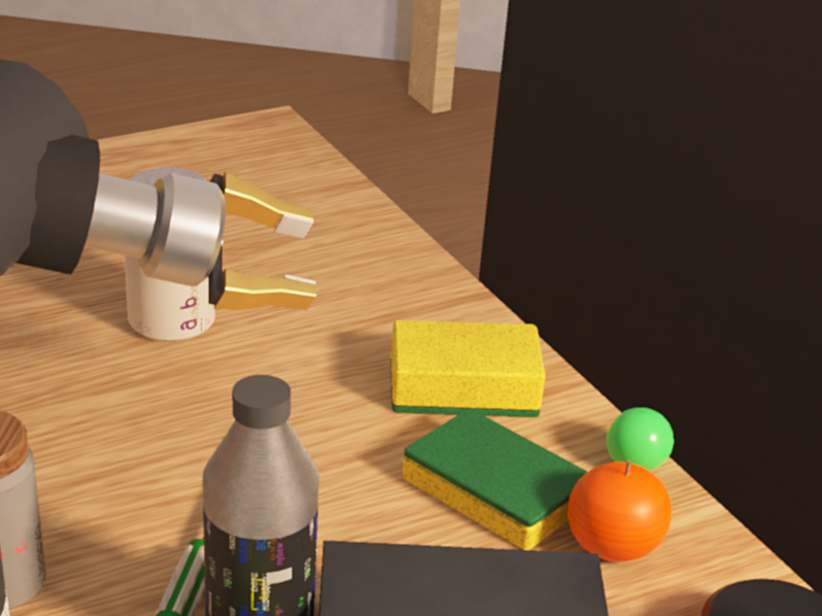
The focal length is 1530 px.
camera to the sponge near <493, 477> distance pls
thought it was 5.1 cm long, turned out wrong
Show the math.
Actual size ≈ 10.9 cm
Edge pixels: (421, 437), (568, 517)
Size in the image = √((568 - 421)² + (517 - 437)²) = 167 px
Depth = focal length · actual size / size in the image = 1530 · 10.9 / 167 = 99.9 cm
